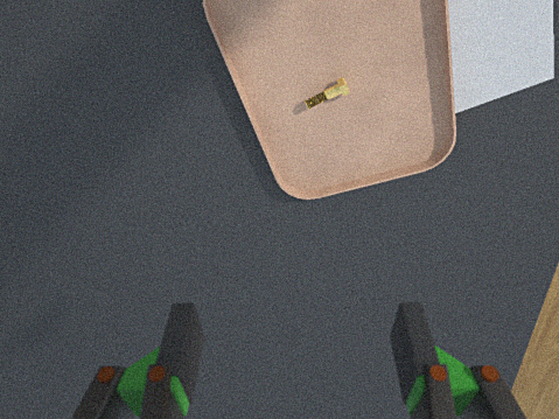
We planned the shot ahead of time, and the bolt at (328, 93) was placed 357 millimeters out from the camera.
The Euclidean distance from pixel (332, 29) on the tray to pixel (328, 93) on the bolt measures 55 millimeters.
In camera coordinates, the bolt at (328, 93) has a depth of 357 millimeters.
